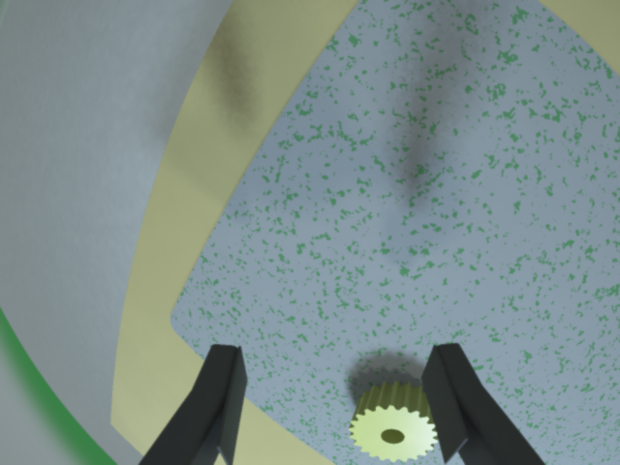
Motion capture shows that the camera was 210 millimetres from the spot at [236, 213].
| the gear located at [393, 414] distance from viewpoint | 176 millimetres. |
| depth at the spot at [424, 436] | 172 millimetres. |
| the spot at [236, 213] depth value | 210 millimetres. |
